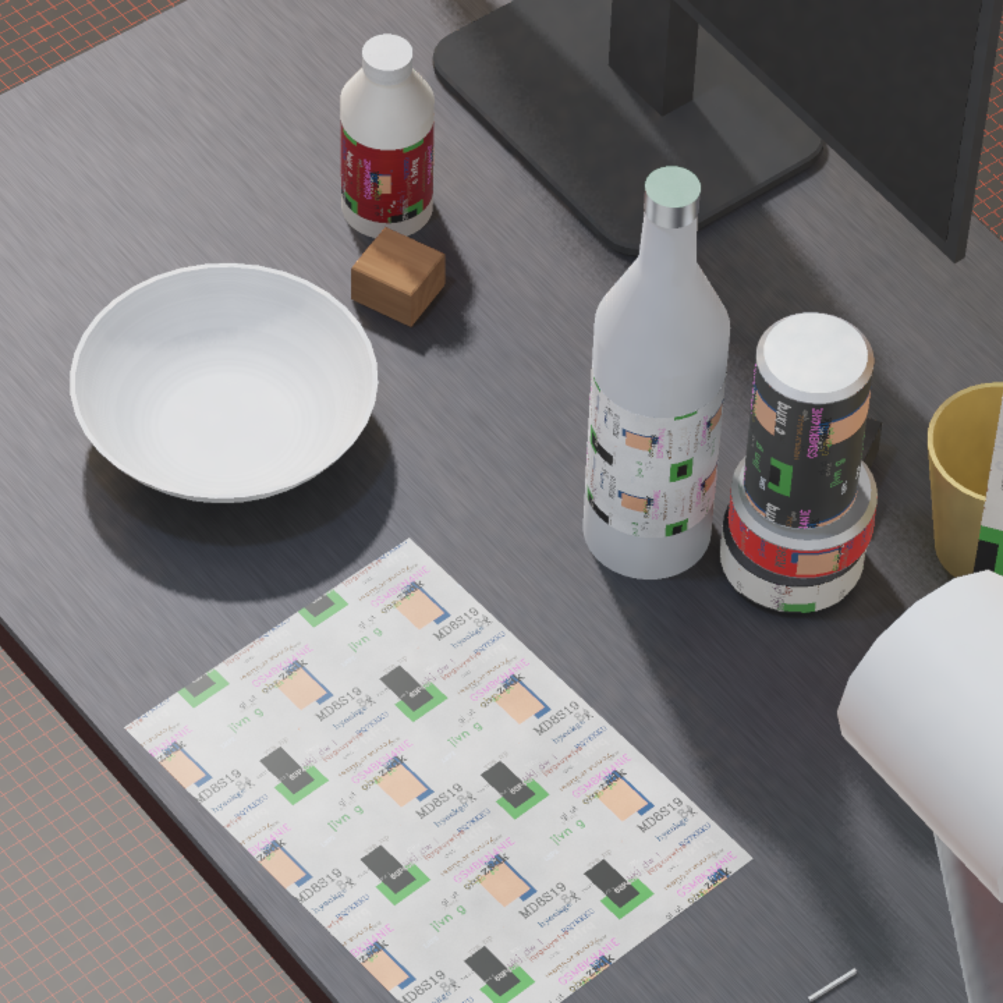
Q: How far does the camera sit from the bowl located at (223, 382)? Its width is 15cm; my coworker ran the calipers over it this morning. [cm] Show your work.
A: Physical span ≈ 15.0 cm (your figure)
Endpoints: (70, 383), (376, 383)
Span in the image = 376 - 70 = 306 px
Focal length ≈ 4550 px
Depth = focal length * physical span / span in the image = 4550 * 15.0 / 306 = 223.0 cm
